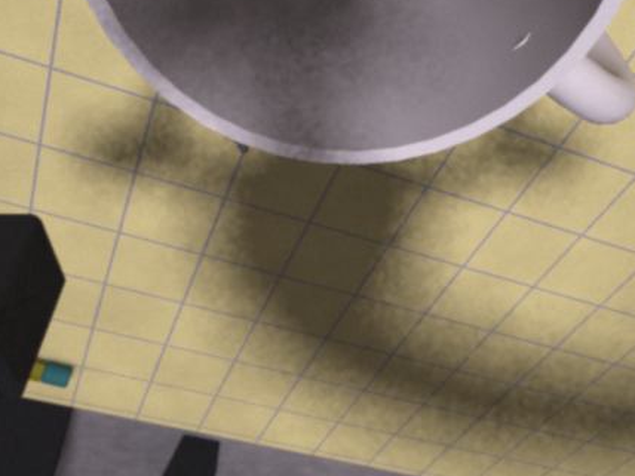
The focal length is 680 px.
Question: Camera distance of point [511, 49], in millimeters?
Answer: 119 mm

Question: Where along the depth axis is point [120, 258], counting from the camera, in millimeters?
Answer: 267 mm

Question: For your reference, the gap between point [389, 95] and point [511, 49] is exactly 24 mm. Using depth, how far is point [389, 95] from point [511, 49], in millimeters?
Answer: 24 mm

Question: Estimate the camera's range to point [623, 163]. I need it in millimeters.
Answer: 223 mm

